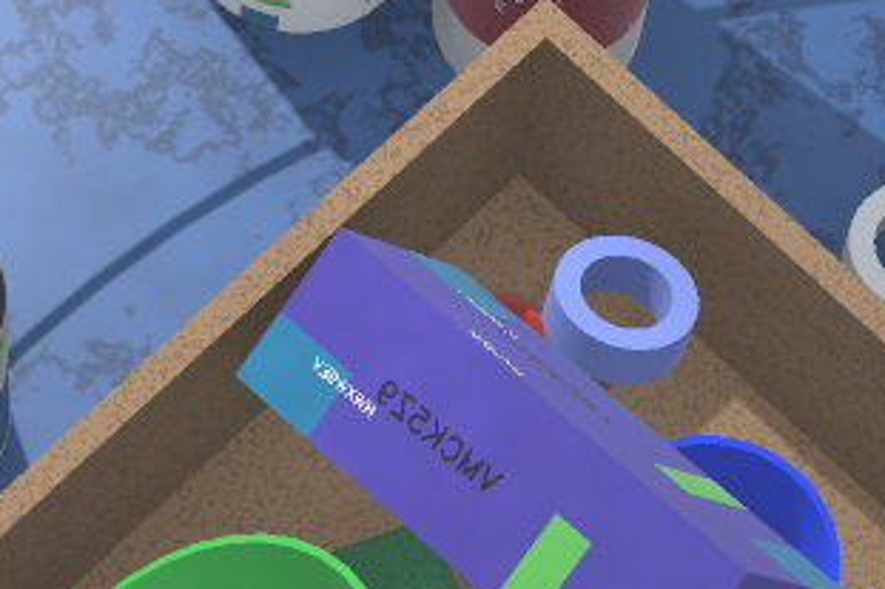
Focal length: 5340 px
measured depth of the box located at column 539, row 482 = 1.67 meters
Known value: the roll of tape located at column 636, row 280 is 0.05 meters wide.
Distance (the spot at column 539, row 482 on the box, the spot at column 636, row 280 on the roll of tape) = 0.16 meters
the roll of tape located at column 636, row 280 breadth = 0.05 meters
